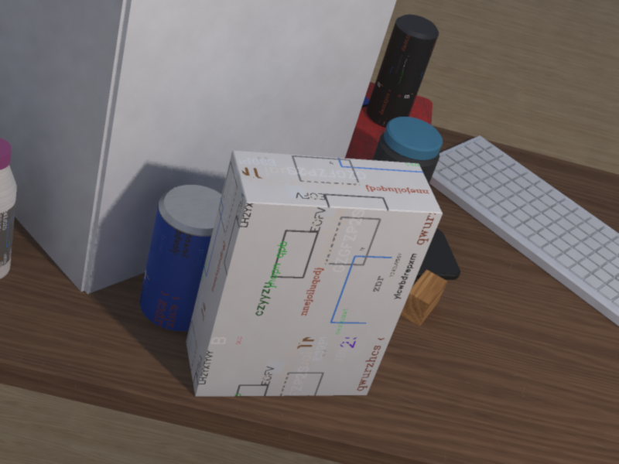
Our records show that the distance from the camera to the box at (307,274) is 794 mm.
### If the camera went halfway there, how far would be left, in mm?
397 mm

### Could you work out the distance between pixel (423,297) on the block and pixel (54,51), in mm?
410 mm

